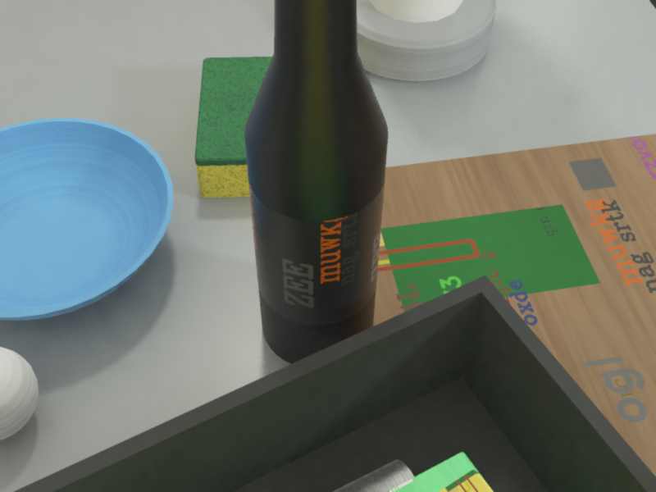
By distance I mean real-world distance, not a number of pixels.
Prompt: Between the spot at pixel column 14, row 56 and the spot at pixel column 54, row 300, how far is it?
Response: About 231 mm.

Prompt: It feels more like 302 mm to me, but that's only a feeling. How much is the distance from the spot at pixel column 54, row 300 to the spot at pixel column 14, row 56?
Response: About 231 mm.

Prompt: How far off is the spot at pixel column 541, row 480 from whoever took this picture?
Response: About 402 mm.

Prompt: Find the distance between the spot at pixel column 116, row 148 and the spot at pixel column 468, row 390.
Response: About 250 mm.

